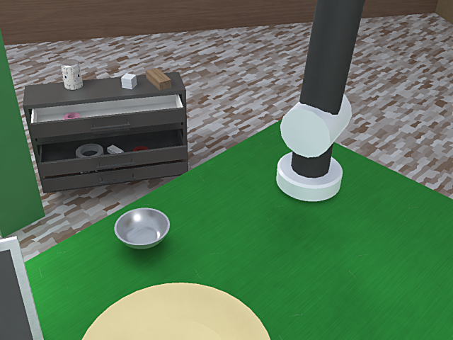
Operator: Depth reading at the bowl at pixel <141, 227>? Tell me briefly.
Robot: Somewhere near 83.5 centimetres.
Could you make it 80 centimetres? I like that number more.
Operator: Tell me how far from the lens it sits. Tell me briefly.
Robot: Roughly 83.5 centimetres.
